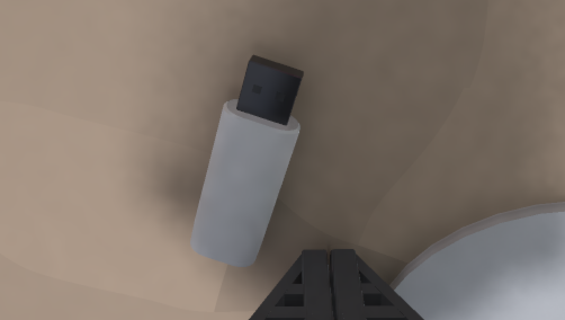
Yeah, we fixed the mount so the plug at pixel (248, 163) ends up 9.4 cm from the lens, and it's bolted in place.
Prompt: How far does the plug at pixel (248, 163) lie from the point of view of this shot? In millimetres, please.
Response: 94 mm

